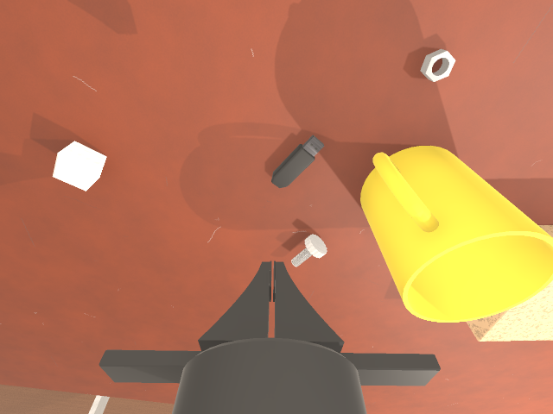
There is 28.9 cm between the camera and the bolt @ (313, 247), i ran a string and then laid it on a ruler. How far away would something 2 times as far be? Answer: It works out to 57.8 cm.
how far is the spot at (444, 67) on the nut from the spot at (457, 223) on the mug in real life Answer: 12 cm
